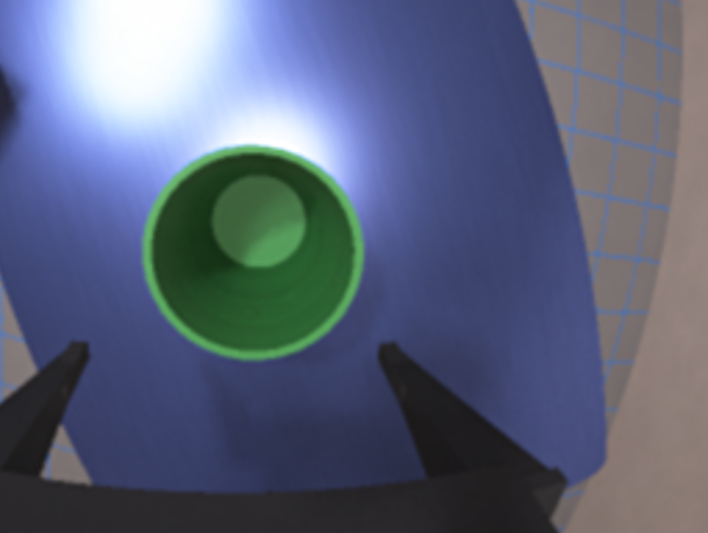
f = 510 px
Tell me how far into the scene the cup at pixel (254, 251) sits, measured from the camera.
I'd estimate 9.9 inches.
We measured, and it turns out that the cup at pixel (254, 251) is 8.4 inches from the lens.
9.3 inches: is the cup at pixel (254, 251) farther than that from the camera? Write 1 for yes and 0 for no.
0
